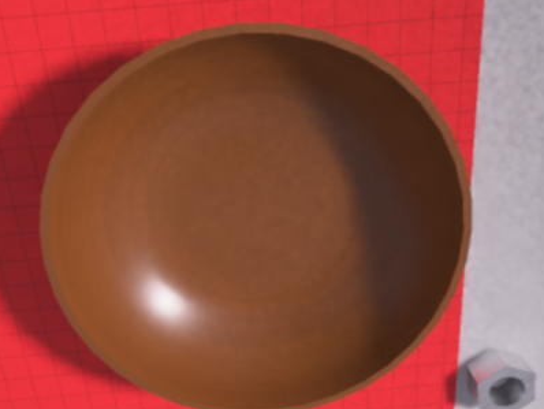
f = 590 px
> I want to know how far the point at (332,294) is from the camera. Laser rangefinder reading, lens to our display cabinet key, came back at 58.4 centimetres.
24.4 centimetres.
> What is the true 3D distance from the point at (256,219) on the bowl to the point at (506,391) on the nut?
14.6 centimetres.
